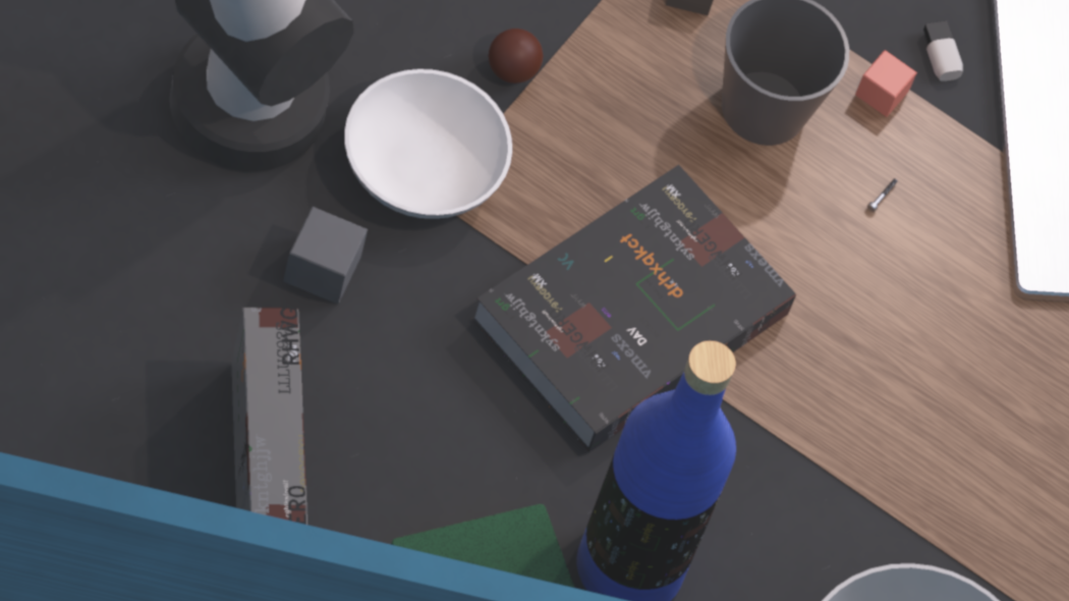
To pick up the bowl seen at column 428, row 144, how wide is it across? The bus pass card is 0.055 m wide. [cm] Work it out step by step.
Depth ≈ 321.5 cm
Endpoints: (345, 144), (511, 144)
Apparent span = 511 − 345 = 166 px
Focal length ≈ 4480 px
Actual span = depth × apparent span ÷ focal length = 321.5 × 166 ÷ 4480 = 11.9 cm
